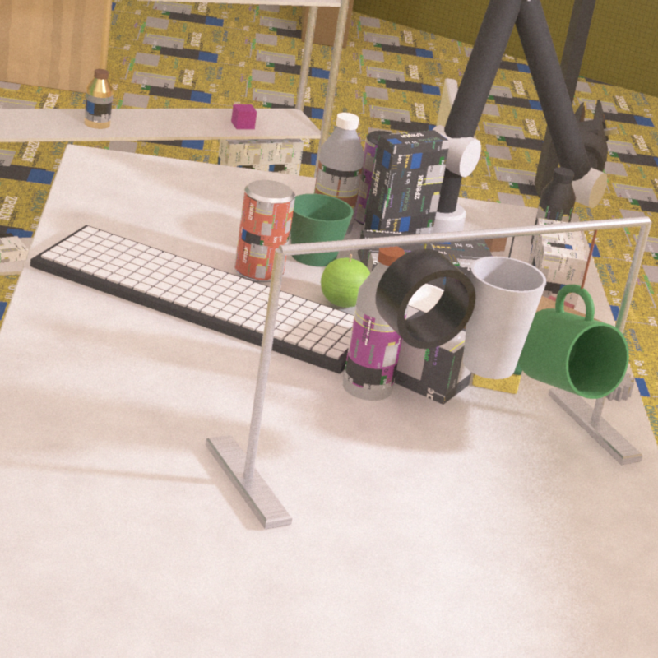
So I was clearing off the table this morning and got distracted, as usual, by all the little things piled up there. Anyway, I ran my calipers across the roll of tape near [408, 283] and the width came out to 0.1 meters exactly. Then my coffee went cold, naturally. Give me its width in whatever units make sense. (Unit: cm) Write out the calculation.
True size = 10.0 cm (your figure)
So the width is 10.0 cm.
